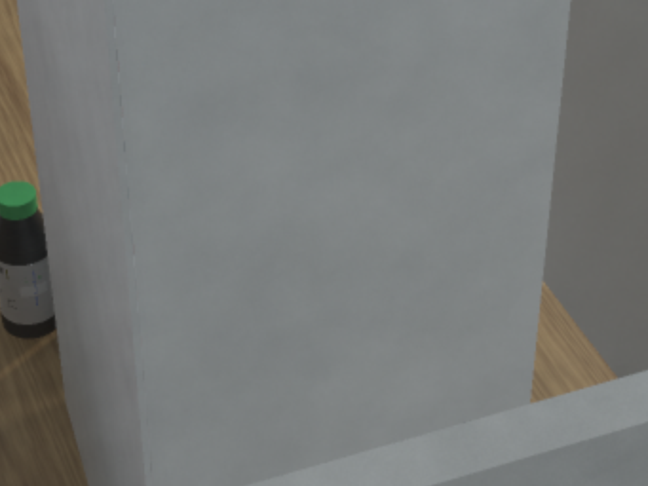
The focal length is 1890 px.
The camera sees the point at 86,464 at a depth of 51.2 in.
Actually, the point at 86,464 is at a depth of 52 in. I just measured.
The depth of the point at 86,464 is 52 in.
